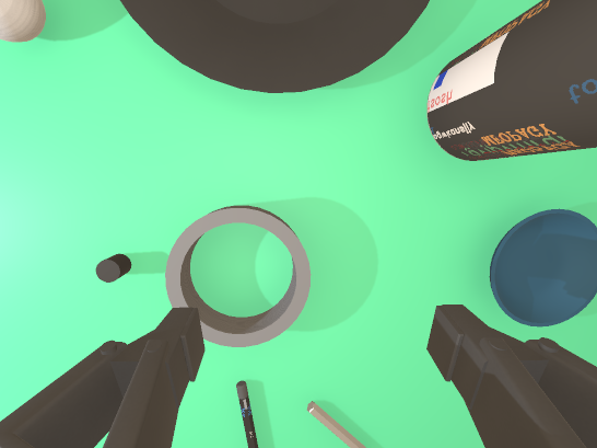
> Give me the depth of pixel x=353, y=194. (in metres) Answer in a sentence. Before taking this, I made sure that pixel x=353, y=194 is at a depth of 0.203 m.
Seen from the camera, pixel x=353, y=194 lies at a depth of 0.203 m.
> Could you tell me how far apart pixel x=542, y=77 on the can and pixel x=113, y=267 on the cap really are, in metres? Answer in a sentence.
The straight-line distance between pixel x=542, y=77 on the can and pixel x=113, y=267 on the cap is 0.246 m.
